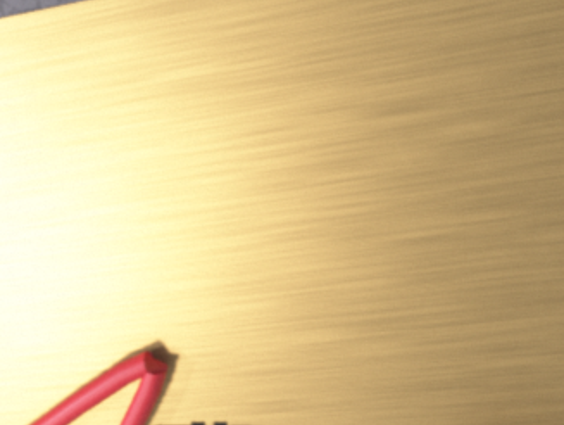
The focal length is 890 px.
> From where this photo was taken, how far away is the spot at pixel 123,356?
Roughly 25.2 cm from the viewpoint.
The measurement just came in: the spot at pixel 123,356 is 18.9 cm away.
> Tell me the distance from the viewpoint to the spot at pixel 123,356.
It's 18.9 cm.
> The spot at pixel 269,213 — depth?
17 cm from the camera.
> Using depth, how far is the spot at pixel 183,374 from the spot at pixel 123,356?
I get 1.3 cm.
